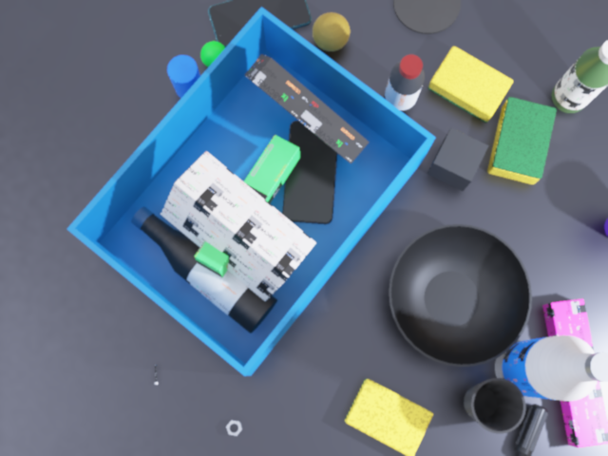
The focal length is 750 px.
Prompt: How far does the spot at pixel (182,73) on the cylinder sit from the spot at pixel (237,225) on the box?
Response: about 267 mm

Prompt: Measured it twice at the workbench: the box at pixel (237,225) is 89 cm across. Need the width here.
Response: About 89 mm, going by the photo. Is 89 cm a typo?

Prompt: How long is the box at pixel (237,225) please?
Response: about 184 mm

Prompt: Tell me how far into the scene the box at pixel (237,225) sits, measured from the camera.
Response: about 948 mm

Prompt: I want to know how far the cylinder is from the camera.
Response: about 1075 mm

